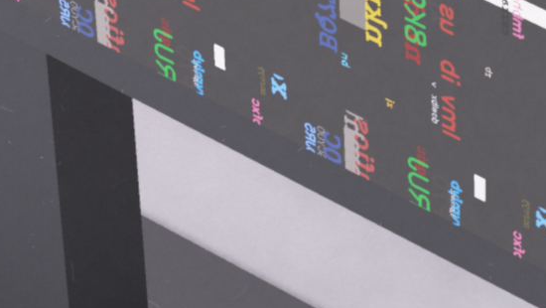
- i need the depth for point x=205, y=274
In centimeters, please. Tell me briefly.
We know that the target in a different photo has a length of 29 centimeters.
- 104.5 centimeters.
